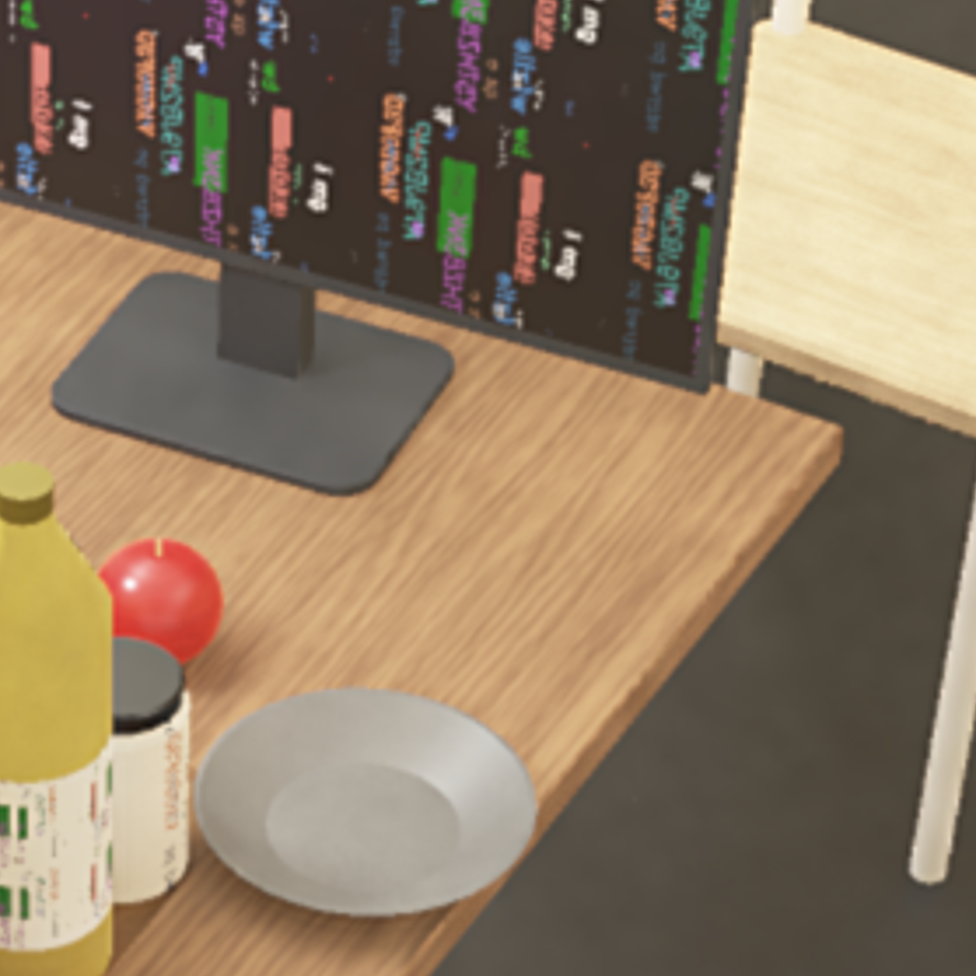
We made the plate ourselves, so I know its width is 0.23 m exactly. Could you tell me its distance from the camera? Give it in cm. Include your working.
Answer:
Real size = 23.0 cm (given)
Edges: (194, 802), (533, 802)
Apparent size = 533 - 194 = 339 px
Focal length ≈ 4140 px
Depth = focal length * real size / apparent size = 4140 * 23.0 / 339 = 280.9 cm
